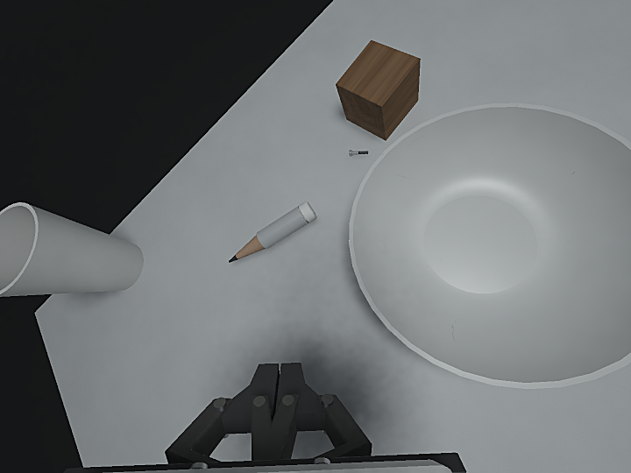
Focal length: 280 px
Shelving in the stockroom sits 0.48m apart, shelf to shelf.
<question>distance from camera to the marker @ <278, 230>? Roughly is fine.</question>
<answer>0.24m</answer>
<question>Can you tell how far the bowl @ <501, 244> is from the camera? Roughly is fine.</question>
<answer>0.2m</answer>
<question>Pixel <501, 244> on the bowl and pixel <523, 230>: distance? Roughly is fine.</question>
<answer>0.02m</answer>
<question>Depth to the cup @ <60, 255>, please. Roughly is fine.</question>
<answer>0.22m</answer>
